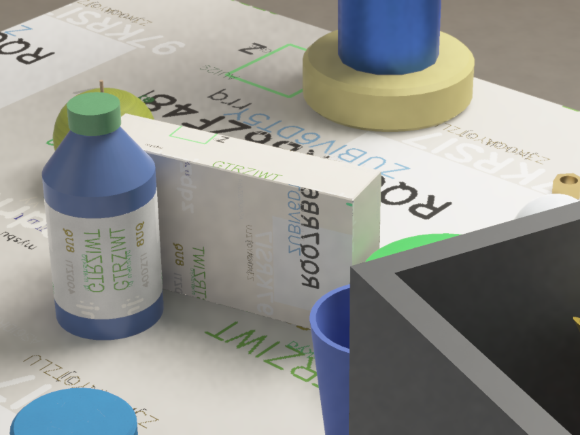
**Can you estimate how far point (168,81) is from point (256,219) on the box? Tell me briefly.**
About 35.3 centimetres apart.

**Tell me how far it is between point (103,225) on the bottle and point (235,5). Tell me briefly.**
Looks like 52.7 centimetres.

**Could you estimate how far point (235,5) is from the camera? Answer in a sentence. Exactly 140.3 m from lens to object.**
I think there's been a mix-up: it looks like 140.3 centimetres, not 140.3 m.

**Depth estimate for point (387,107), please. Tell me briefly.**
117.2 centimetres.

